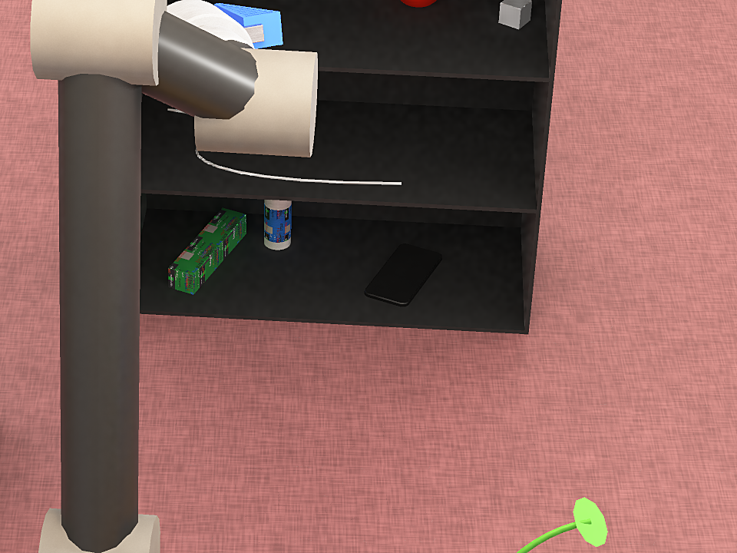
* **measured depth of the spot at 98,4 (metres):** 1.41
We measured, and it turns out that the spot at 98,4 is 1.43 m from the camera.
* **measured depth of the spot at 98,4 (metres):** 1.43
